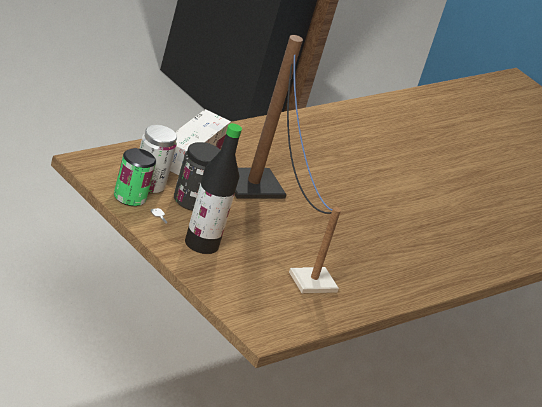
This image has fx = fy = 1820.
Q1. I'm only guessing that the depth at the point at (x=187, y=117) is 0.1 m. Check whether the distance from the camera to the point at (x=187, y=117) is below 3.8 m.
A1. no

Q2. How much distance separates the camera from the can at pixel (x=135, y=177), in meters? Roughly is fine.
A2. roughly 4 m

